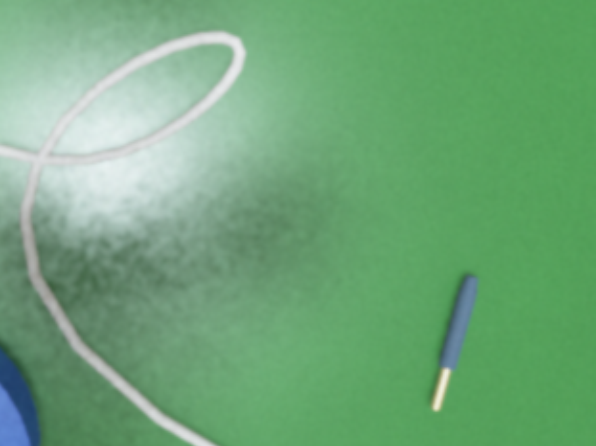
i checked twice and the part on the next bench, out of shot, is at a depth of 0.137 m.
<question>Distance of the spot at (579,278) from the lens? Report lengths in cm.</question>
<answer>roughly 32.1 centimetres</answer>
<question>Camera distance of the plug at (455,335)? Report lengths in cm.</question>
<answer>roughly 30.7 centimetres</answer>
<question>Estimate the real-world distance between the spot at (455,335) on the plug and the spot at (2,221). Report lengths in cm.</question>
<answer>roughly 17.6 centimetres</answer>
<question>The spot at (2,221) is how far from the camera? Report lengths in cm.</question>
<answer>roughly 26.8 centimetres</answer>
